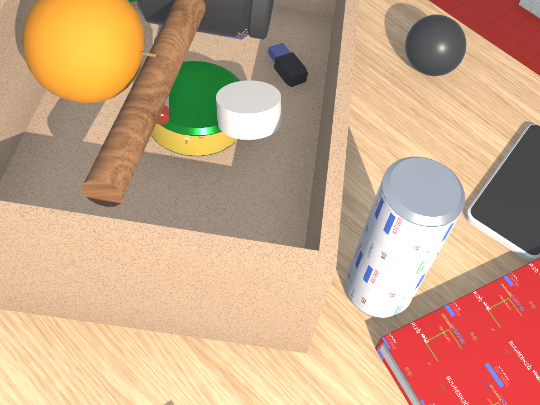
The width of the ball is 5.8 cm.
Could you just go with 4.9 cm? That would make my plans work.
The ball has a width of 5.8 cm.
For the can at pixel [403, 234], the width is 5 cm.
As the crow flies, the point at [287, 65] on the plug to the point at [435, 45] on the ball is 14.1 cm.
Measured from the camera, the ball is 63.4 cm away.
